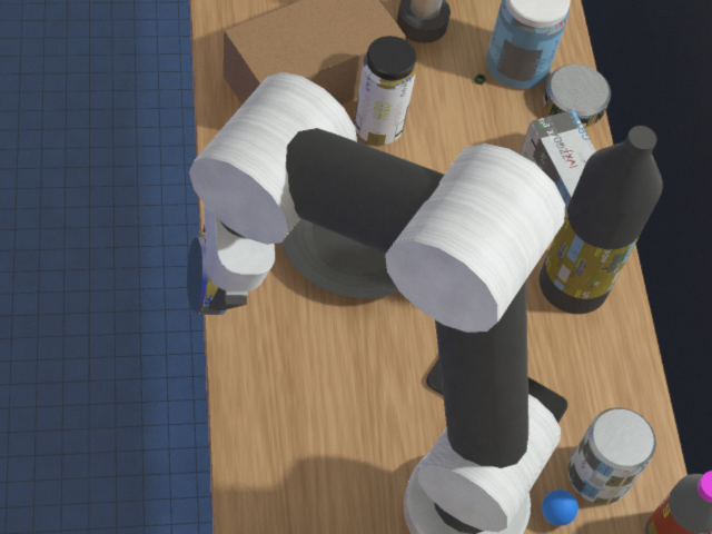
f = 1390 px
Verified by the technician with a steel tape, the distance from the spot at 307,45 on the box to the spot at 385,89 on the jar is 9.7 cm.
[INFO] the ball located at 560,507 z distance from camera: 115.3 cm.
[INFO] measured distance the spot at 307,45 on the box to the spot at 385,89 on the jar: 9.7 cm.
